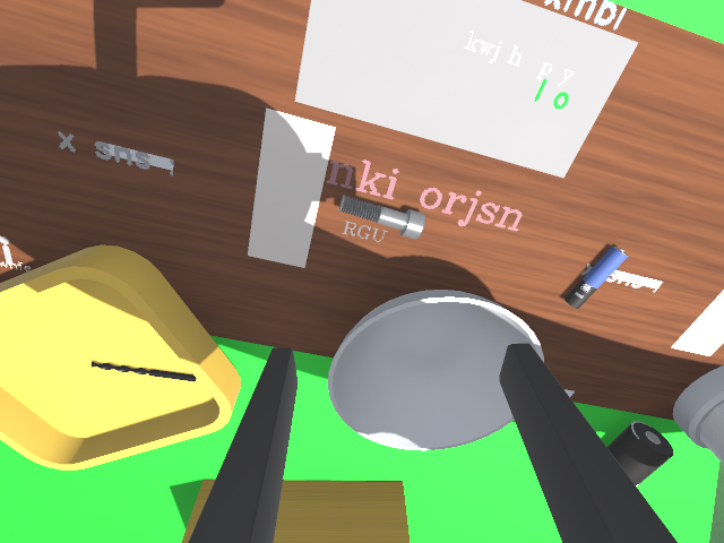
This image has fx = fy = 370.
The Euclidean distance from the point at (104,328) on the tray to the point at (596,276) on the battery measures 12.8 inches.
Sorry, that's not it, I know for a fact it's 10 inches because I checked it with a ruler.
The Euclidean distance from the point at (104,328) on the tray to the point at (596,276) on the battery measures 10 inches.
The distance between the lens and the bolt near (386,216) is 6.2 inches.
